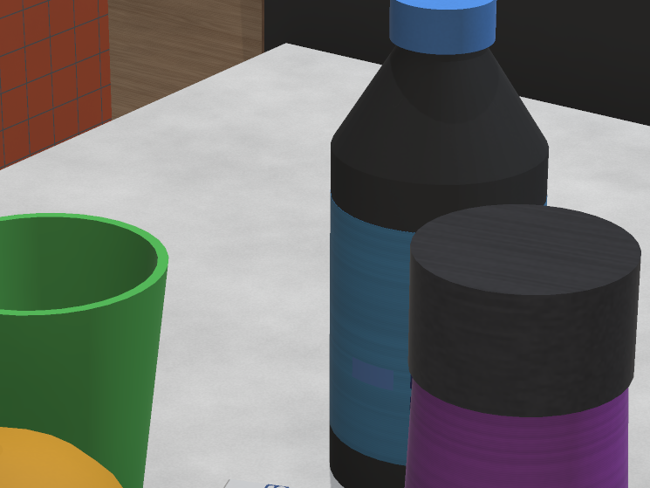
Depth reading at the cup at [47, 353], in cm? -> 65.8 cm
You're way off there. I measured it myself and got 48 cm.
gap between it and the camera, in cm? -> 48 cm
